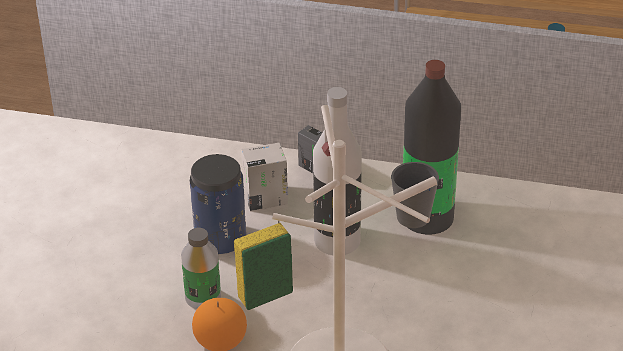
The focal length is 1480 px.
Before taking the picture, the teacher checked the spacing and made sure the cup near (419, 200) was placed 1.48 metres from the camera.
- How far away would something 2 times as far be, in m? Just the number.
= 2.96
